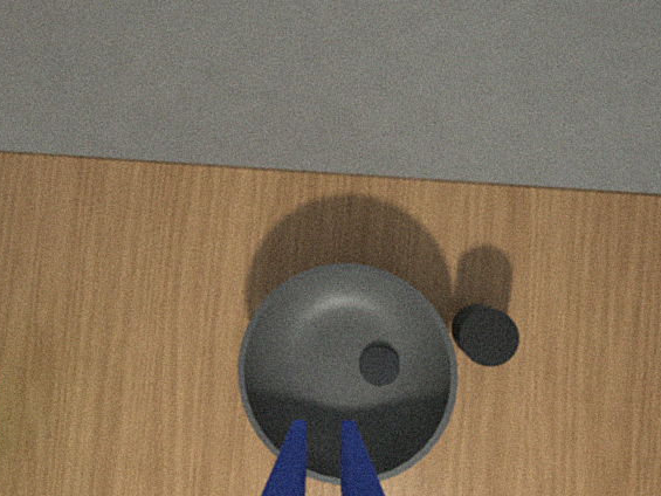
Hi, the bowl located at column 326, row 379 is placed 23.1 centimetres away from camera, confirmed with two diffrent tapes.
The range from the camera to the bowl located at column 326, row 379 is 23.1 centimetres.
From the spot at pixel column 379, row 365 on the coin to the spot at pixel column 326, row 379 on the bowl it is 2.7 centimetres.
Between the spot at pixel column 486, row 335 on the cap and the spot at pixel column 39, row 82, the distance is 136.8 centimetres.
